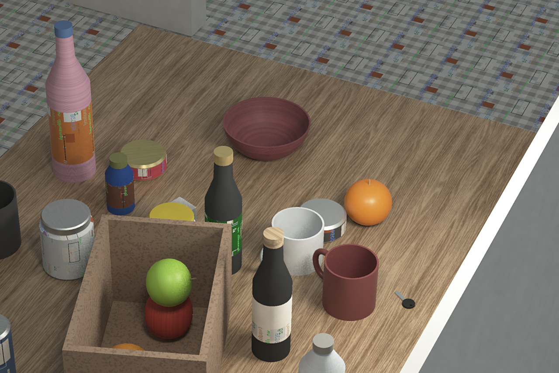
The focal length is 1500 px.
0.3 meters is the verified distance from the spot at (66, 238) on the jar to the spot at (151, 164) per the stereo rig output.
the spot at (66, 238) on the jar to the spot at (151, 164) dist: 0.3 meters
